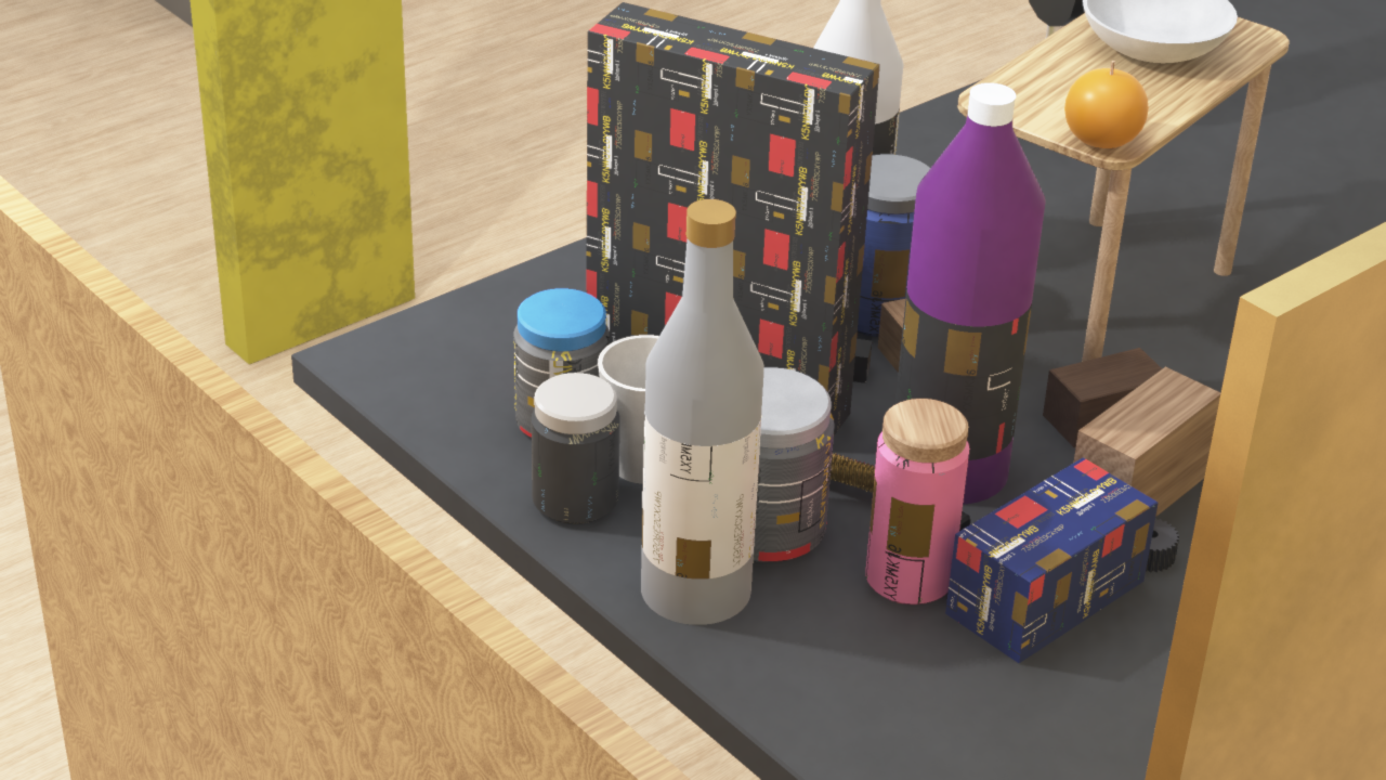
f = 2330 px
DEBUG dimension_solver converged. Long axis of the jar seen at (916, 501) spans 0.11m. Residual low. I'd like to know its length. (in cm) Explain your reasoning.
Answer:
True size = 11.0 cm (your figure)
Answer: 11.0 cm
